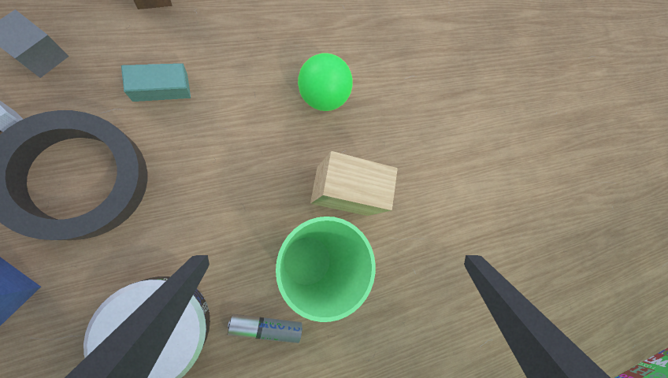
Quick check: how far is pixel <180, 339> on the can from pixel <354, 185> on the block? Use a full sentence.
Taking depth into account, pixel <180, 339> on the can and pixel <354, 185> on the block are 18.8cm apart.

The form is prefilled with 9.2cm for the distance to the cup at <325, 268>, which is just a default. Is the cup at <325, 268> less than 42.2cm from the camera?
Yes.

